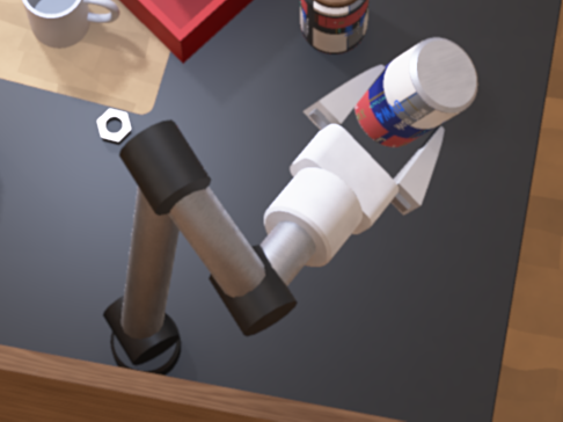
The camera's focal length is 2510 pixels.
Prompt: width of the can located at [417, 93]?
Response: 0.07 m

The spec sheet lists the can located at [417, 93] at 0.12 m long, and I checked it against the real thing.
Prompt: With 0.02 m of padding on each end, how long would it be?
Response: 0.16 m

